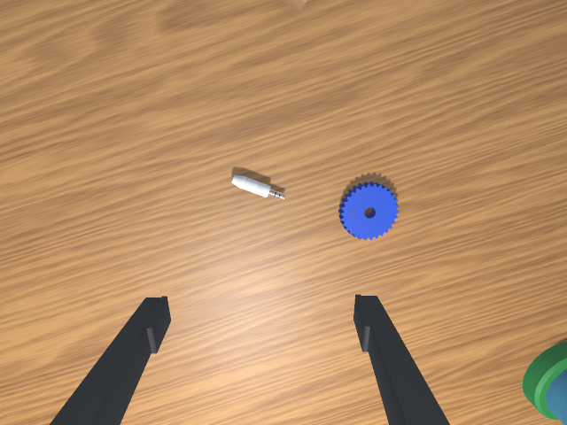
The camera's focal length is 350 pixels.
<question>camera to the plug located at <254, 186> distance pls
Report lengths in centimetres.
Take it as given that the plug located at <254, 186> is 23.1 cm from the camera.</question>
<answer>23.1 cm.</answer>
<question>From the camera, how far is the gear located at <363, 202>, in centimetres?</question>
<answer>The camera is 24.2 cm from the gear located at <363, 202>.</answer>
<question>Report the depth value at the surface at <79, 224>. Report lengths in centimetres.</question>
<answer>Depth: 23.7 cm.</answer>
